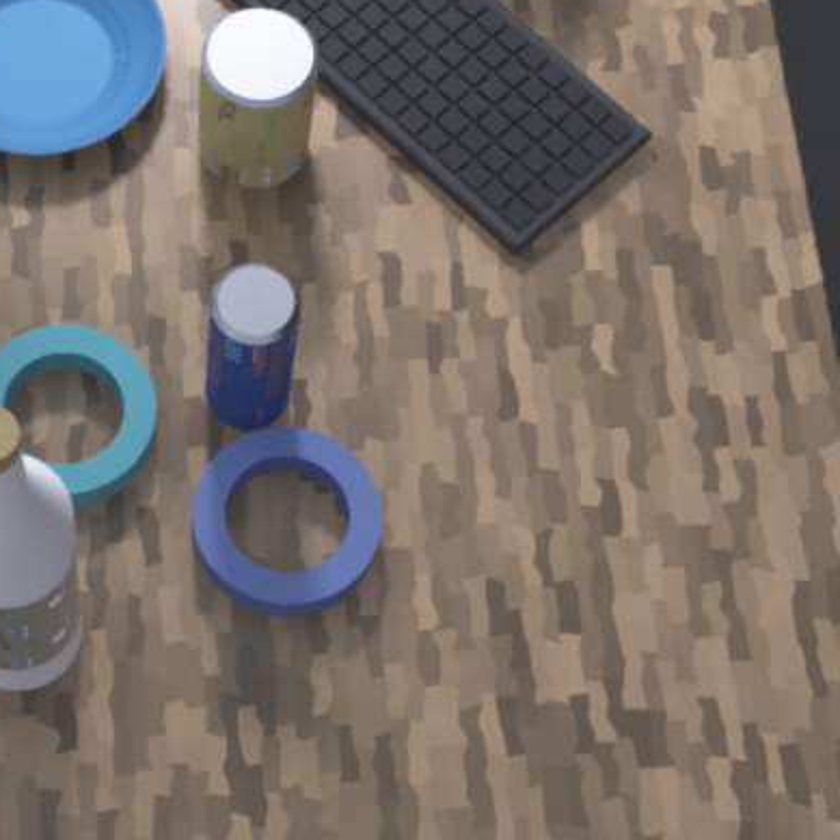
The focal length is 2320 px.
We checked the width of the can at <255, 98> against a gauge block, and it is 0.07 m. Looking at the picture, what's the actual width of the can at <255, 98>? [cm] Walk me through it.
Real span = 7.0 cm (as stated)
No estimate is needed, so the answer is 7.0 cm.
